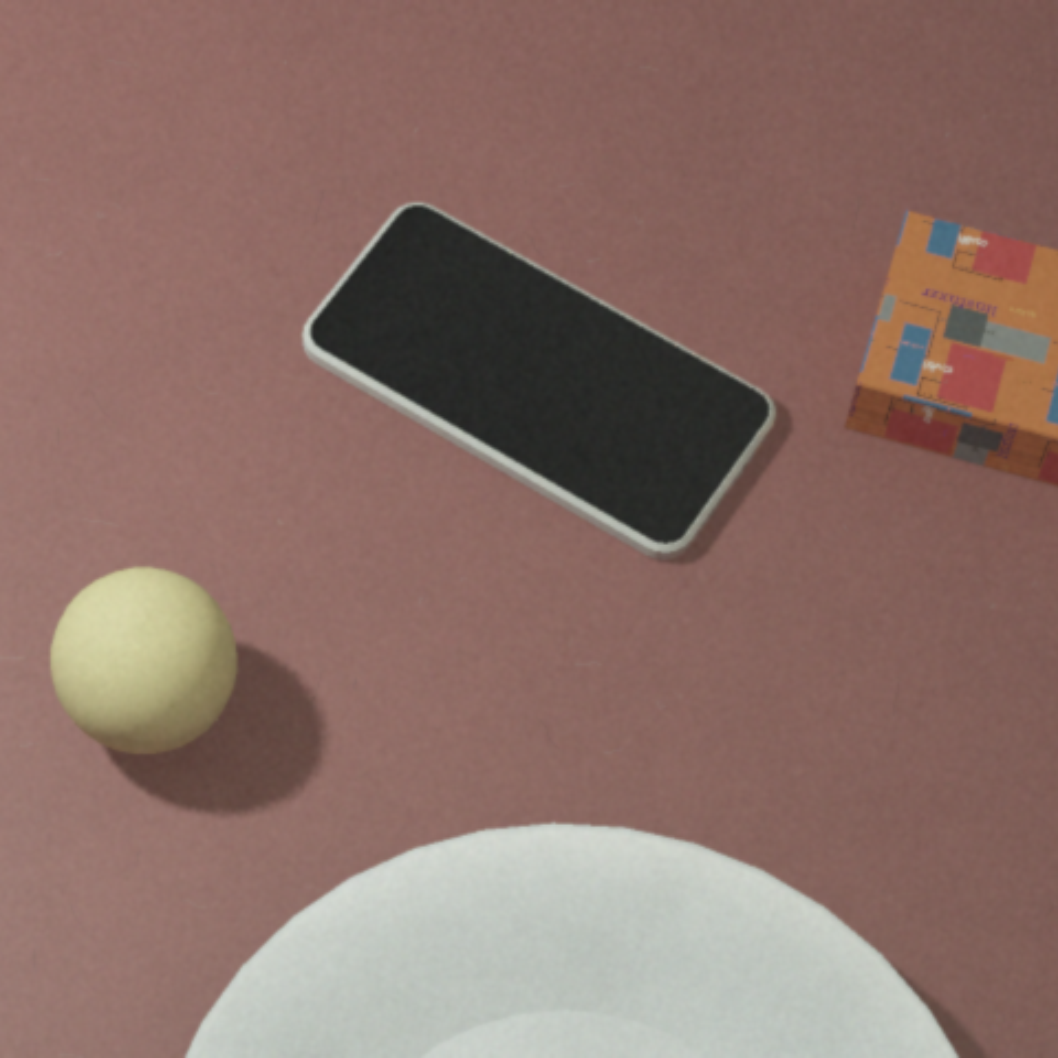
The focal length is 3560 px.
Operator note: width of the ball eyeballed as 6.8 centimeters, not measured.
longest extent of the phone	14.6 centimeters
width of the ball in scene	5.5 centimeters
